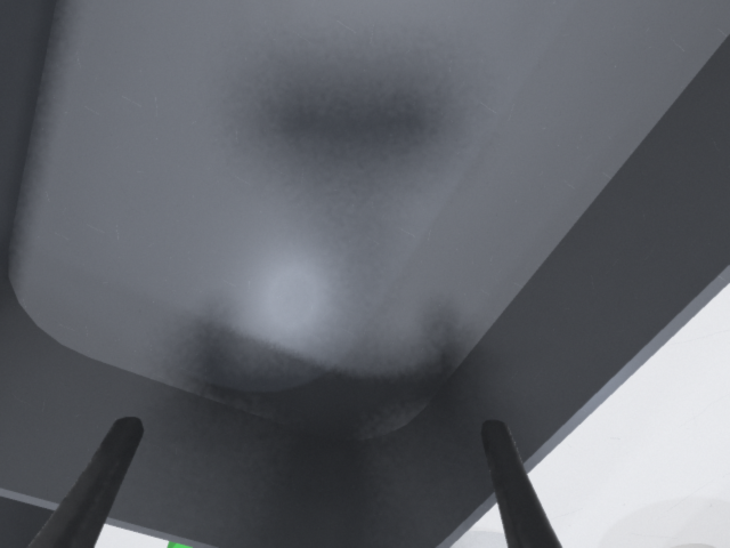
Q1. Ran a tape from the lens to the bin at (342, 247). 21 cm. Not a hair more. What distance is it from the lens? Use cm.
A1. It's 21 cm away.

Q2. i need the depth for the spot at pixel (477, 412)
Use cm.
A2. That's 21.4 cm.

